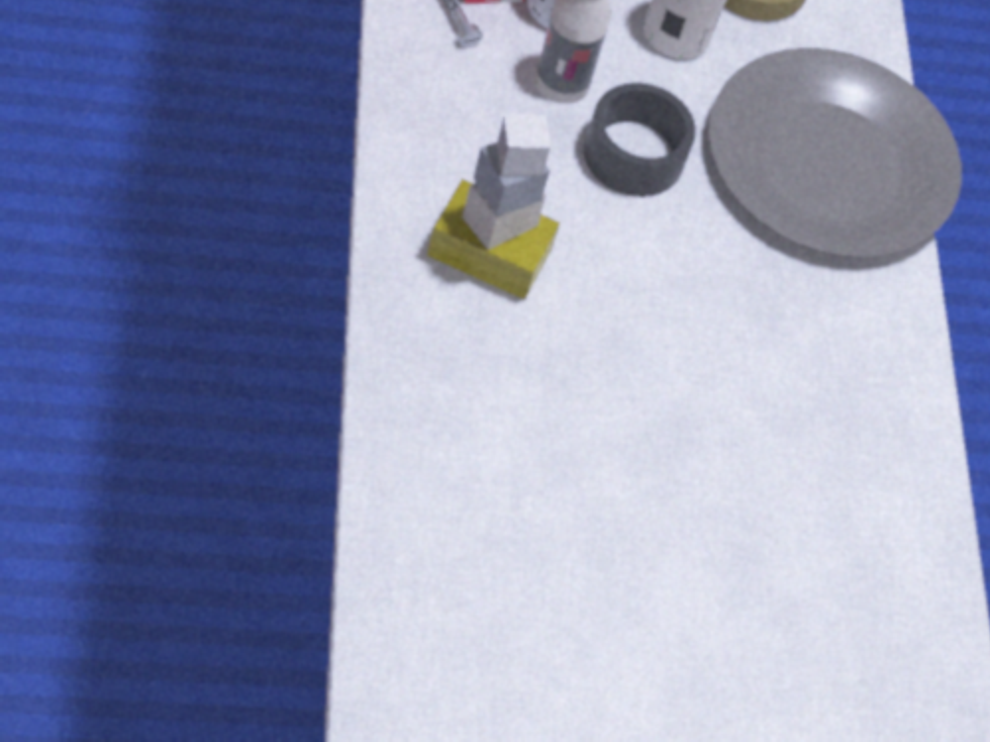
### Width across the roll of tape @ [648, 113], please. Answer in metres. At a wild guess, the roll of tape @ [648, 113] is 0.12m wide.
0.09m

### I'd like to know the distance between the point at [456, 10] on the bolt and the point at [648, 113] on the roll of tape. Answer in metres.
0.21m

